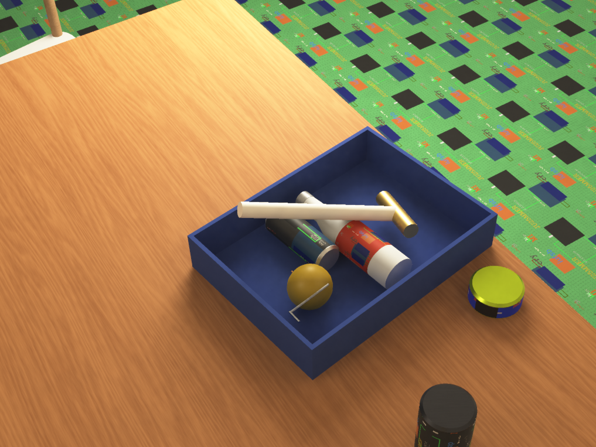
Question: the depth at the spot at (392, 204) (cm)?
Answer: 149.7cm

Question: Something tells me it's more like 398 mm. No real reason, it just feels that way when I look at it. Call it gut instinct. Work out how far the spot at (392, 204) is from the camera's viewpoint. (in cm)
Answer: 149.7cm

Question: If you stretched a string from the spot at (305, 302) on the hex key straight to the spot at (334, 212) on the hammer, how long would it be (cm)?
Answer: 16cm

